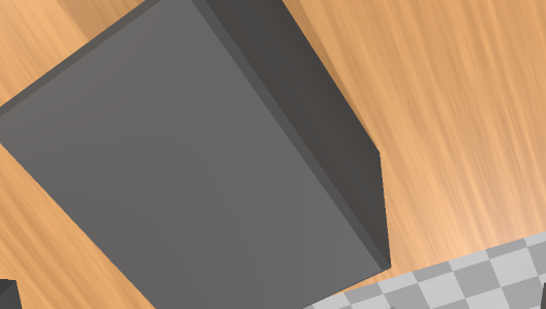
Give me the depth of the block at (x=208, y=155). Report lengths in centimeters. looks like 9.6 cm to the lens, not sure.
Roughly 10.2 cm.
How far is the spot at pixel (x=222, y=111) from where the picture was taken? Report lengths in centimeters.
Roughly 9.8 cm.
